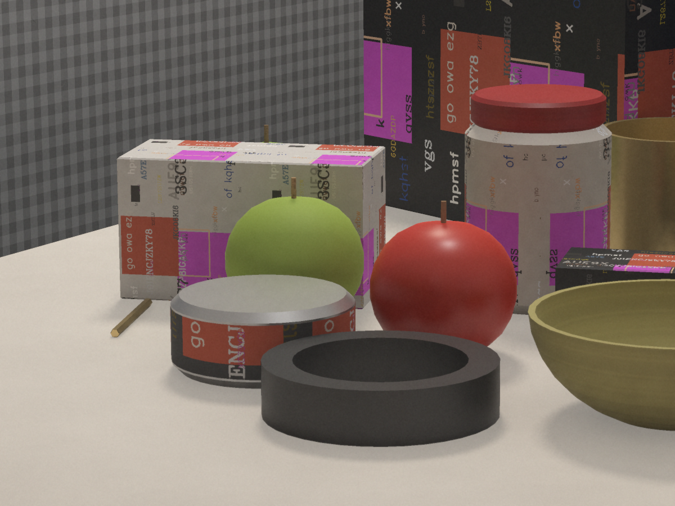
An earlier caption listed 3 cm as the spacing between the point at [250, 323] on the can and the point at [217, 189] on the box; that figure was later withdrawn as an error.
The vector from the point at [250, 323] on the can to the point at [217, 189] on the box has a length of 17 cm.
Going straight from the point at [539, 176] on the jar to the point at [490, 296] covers 11 cm.
